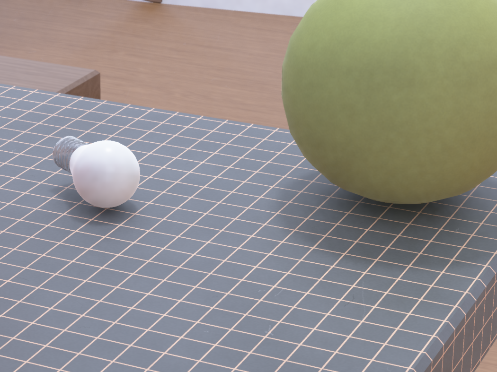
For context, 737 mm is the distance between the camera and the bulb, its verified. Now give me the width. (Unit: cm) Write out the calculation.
Distance = 73.7 cm (as stated)
Edges: (74, 184), (124, 146)
Apparent span = √((124 − 74)² + (184 − 146)²) = 63 px
Focal length ≈ 1650 px
Actual span = distance × apparent span / focal length = 73.7 × 63 / 1650 = 2.8 cm
